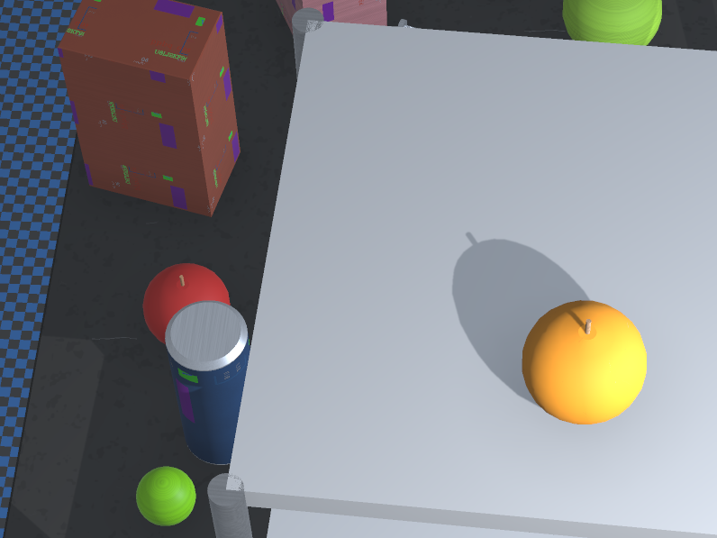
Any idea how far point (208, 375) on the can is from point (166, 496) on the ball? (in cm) about 10.1 centimetres
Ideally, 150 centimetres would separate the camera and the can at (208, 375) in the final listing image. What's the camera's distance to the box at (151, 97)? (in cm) about 149.4 centimetres
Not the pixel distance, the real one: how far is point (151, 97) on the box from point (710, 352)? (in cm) about 53.3 centimetres
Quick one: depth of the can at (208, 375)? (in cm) about 137.8 centimetres
